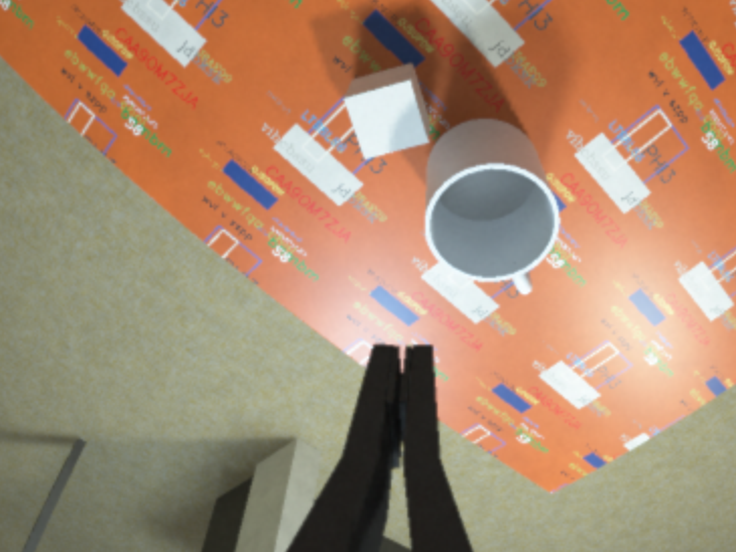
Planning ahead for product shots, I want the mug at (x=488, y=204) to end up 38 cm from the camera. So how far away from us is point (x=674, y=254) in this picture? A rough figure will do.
46 cm
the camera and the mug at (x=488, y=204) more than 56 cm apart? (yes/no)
no
